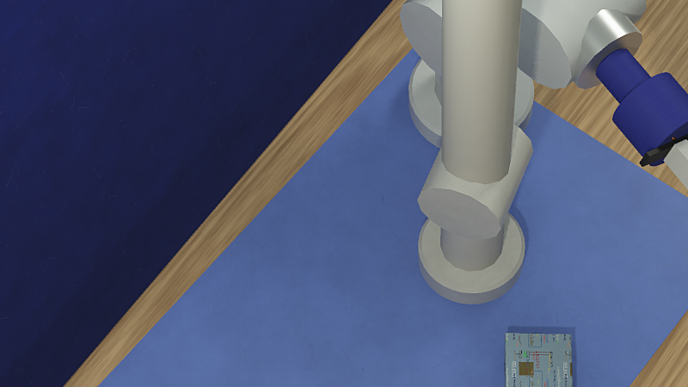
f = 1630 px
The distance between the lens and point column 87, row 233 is 226 cm.
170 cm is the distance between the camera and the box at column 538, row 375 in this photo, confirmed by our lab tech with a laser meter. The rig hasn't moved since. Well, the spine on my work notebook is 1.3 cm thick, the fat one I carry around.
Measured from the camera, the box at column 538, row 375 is 170 cm away.
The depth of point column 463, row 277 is 175 cm.
